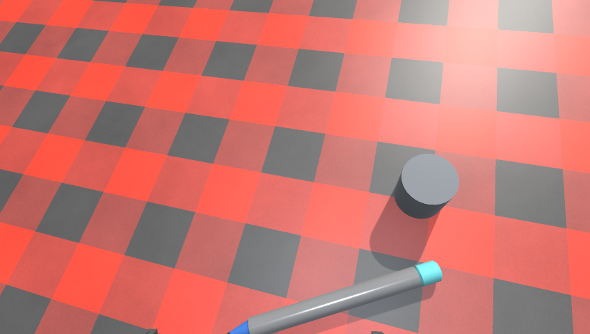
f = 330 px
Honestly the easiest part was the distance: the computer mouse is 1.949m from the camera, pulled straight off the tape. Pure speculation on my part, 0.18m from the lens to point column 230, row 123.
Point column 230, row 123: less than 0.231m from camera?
Yes
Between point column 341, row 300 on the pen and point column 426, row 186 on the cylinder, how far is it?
Around 0.061m.
